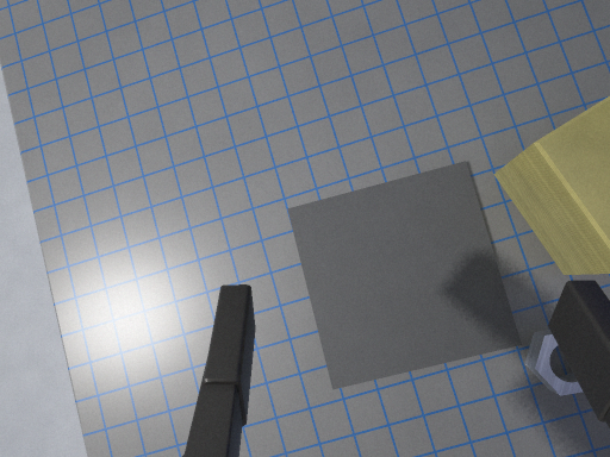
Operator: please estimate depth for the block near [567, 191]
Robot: around 17.8 cm
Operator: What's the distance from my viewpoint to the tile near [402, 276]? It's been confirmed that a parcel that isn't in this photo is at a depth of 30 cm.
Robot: around 23.2 cm
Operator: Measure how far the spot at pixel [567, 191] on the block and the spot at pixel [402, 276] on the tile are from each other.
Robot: around 8.2 cm
